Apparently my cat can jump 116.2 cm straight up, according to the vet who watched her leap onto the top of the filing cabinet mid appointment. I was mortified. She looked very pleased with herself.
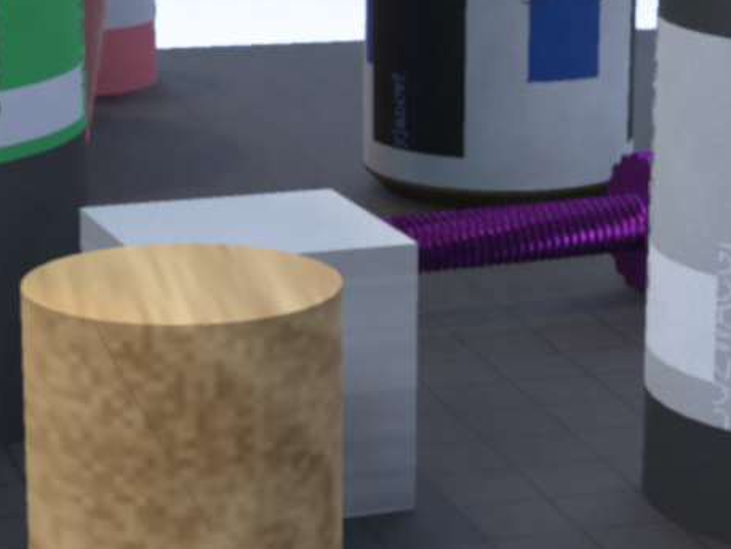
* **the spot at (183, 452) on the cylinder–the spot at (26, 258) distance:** 8.7 cm
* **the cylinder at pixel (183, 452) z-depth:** 29.6 cm
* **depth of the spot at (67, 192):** 38.4 cm
